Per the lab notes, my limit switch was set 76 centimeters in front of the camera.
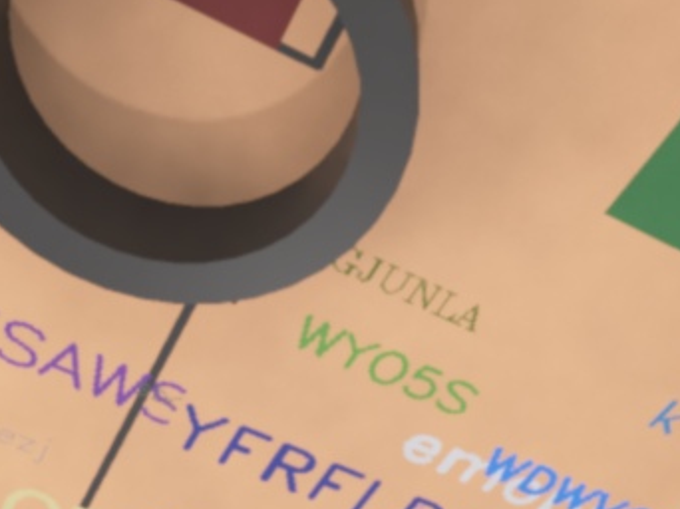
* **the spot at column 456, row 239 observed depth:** 23 centimeters.
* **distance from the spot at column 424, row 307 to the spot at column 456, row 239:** 2 centimeters.
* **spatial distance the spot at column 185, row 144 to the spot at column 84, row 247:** 3 centimeters.
